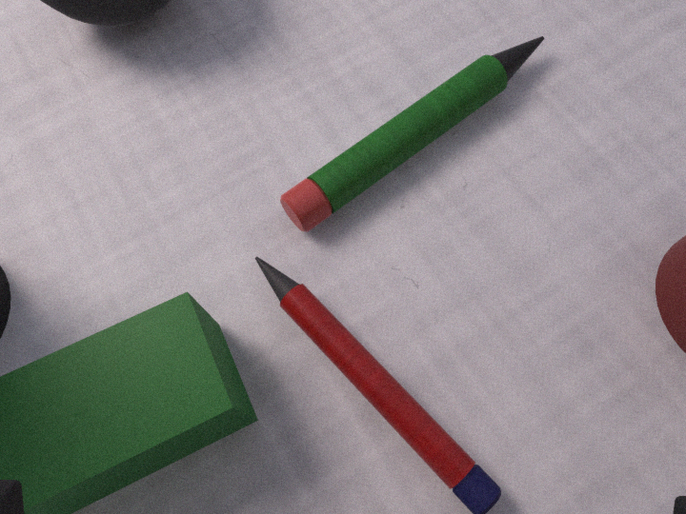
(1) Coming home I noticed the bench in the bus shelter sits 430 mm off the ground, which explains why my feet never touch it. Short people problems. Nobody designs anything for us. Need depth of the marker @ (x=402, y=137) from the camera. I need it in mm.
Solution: roughly 172 mm
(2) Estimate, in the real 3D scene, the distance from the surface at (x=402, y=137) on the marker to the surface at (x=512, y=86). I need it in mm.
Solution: roughly 55 mm
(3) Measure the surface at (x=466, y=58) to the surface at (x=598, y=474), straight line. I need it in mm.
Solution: roughly 150 mm
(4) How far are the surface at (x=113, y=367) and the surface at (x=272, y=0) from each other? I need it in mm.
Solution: roughly 163 mm
